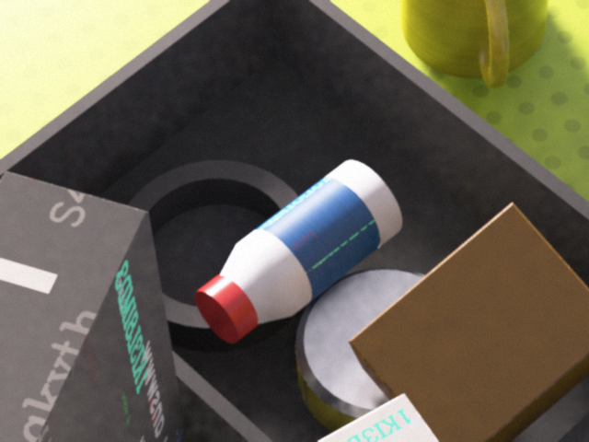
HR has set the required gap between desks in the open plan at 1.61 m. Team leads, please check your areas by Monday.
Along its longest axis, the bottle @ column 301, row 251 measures 0.109 m.
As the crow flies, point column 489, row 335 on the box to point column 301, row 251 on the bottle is 0.13 m.
